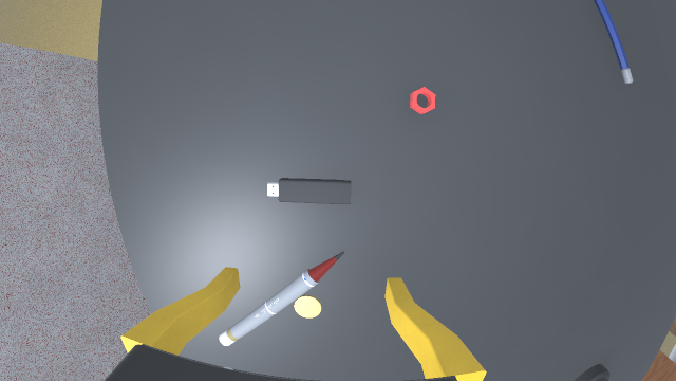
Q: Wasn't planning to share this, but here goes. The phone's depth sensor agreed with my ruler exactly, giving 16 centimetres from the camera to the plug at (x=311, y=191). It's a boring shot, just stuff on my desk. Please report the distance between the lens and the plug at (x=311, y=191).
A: 16 centimetres
